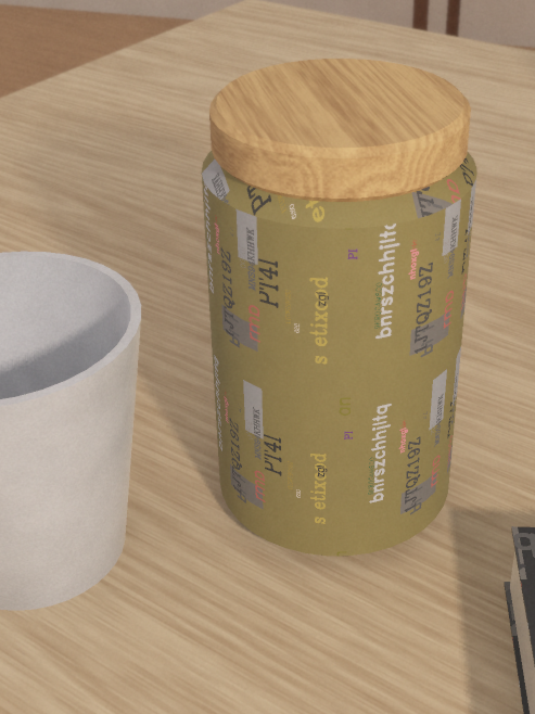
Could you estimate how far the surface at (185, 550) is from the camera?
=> roughly 352 mm
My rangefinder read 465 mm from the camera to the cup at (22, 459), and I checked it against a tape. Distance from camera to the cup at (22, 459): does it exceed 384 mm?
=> yep
